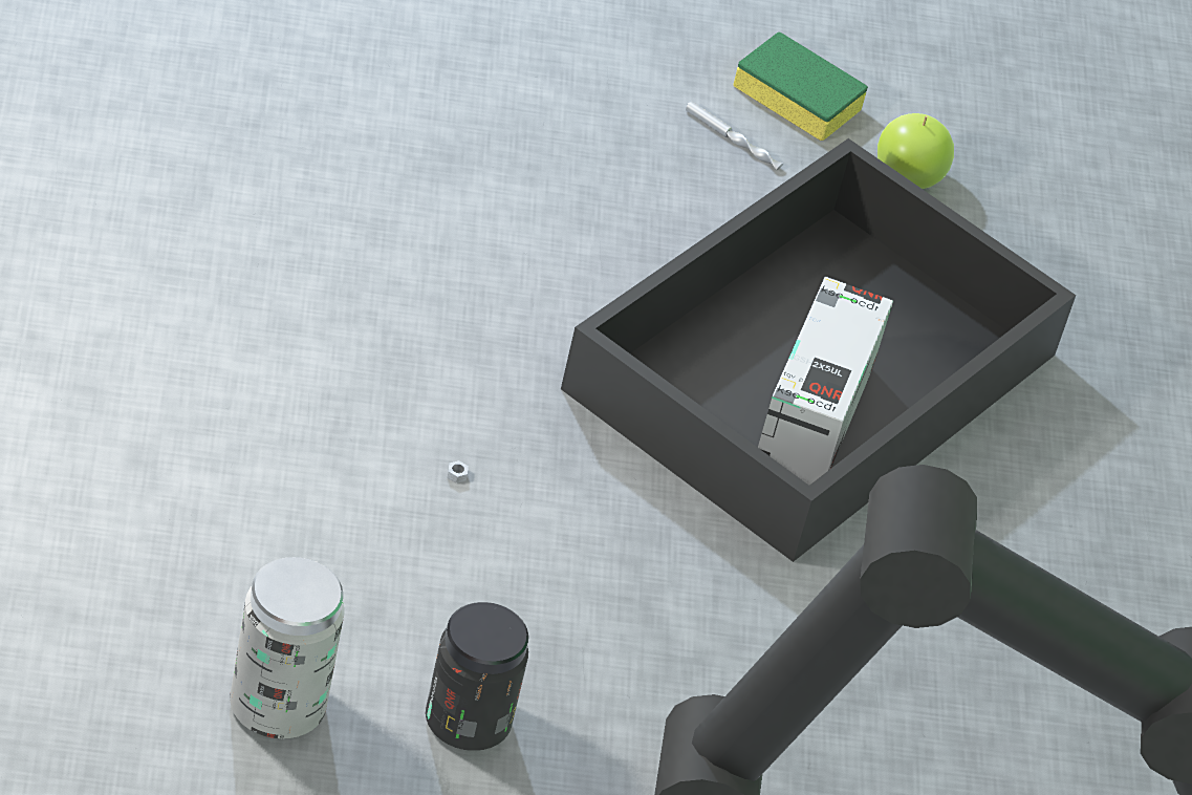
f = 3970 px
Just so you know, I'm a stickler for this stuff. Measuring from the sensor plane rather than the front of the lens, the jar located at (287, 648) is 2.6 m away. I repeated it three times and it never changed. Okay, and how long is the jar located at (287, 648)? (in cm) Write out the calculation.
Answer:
Depth ≈ 260.0 cm (from the question)
Edge pixels: (273, 738), (302, 558)
Apparent size = √((302 − 273)² + (738 − 558)²) = 182 px
Real size = depth × apparent size ÷ focal length = 260.0 × 182 ÷ 3970 = 11.9 cm
